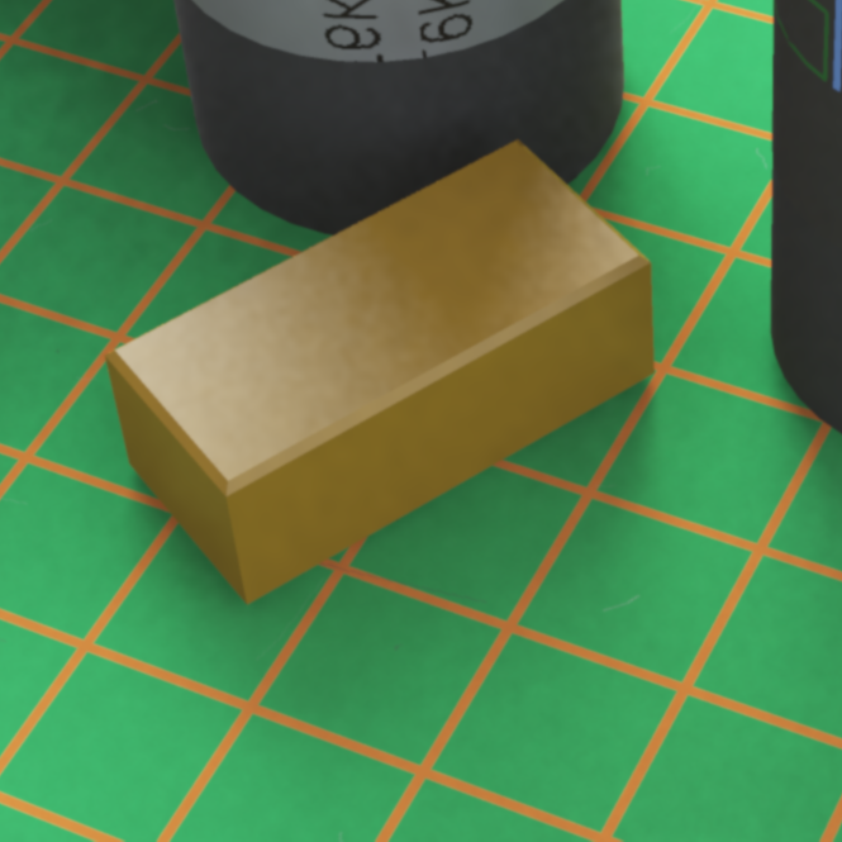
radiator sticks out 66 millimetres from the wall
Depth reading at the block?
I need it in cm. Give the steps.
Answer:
True size ≈ 4.3 cm
Opposite edges: (321, 242), (458, 483)
Apparent size = √((458 - 321)² + (483 - 242)²) = 277 px
Focal length ≈ 2970 px
Depth = focal length × true size / apparent size = 2970 × 4.3 / 277 = 46.1 cm
